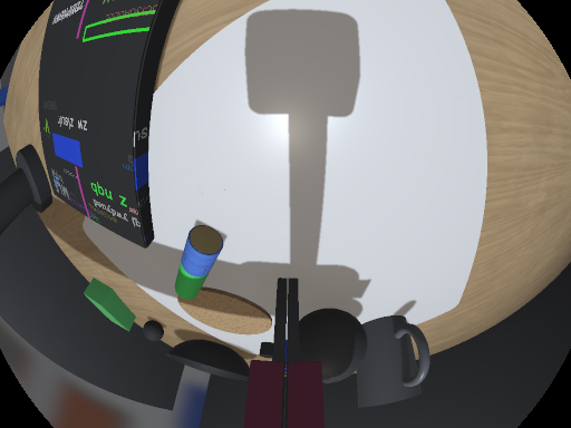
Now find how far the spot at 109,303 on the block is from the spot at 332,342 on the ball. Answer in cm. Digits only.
34.5
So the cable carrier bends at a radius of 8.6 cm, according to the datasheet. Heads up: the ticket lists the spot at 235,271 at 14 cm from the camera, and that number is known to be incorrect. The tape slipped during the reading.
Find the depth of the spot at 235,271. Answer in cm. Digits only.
13.4
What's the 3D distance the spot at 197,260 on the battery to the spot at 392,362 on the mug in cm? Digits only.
18.8
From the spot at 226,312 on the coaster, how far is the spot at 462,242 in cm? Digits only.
21.6
